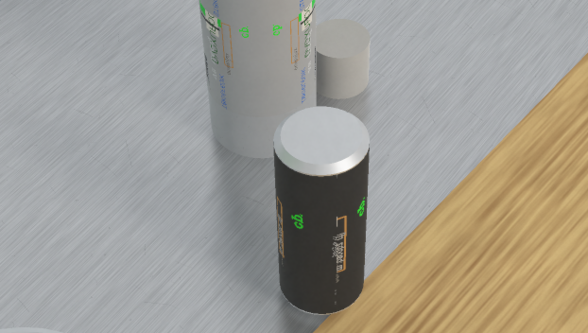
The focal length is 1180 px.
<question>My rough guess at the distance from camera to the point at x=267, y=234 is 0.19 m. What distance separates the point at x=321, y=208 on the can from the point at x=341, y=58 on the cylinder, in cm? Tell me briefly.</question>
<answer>It's about 20.8 centimetres.</answer>
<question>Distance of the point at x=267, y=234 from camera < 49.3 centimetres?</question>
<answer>No.</answer>
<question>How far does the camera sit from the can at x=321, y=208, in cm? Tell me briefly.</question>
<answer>It's about 65 centimetres away.</answer>
